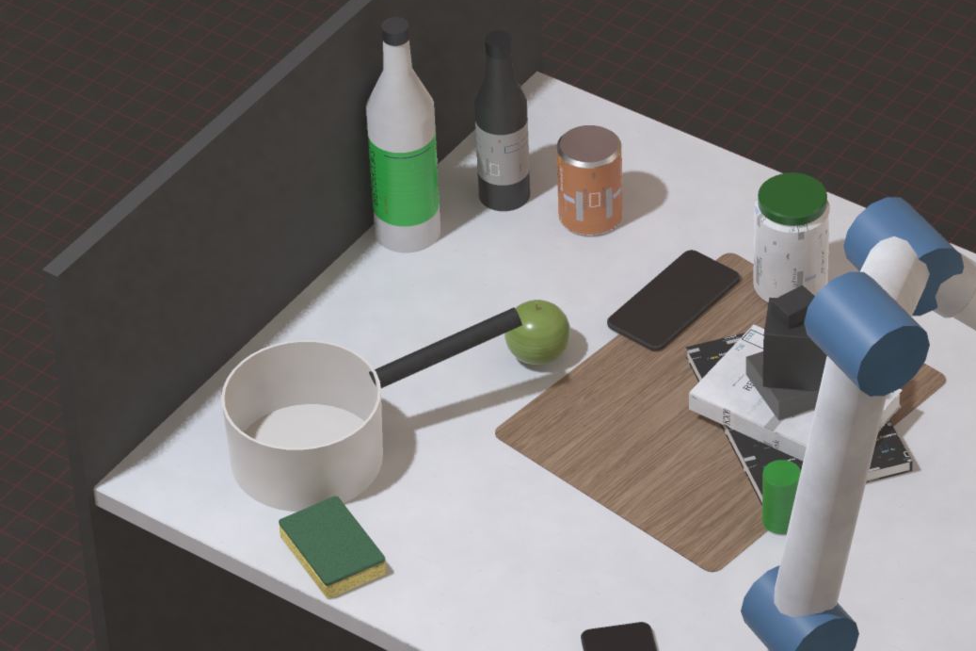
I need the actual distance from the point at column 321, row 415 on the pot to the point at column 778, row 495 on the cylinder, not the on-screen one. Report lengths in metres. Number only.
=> 0.53
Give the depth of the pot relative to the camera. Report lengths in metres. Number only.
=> 4.41
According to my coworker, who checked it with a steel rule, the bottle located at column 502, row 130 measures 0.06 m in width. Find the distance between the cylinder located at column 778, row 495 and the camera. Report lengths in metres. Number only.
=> 4.31
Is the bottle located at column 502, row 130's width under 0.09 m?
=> Yes
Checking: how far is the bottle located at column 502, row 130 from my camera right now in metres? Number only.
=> 4.67
